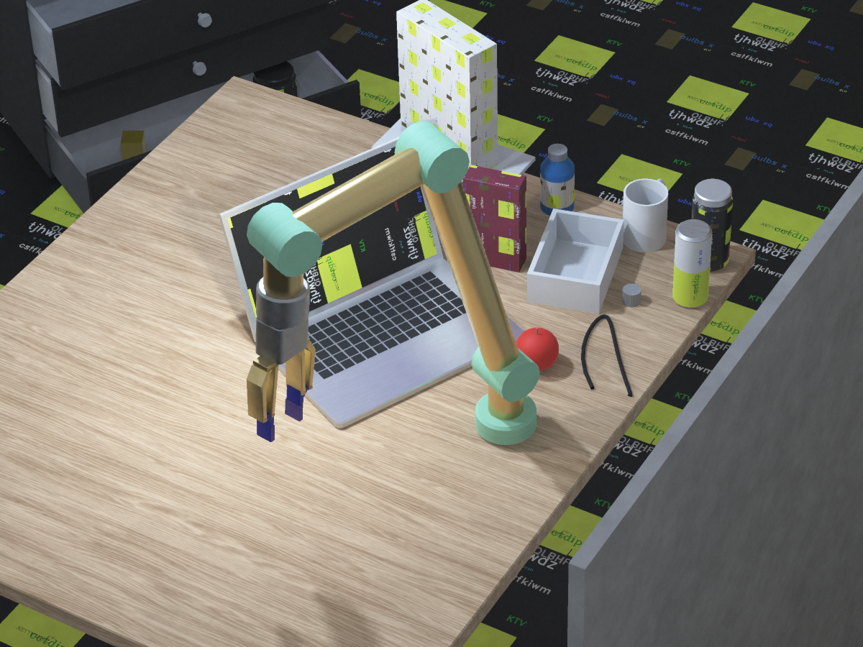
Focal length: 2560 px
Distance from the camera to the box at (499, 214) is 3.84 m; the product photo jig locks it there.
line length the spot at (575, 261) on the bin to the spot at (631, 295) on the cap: 0.13 m.
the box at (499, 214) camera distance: 3.84 m.
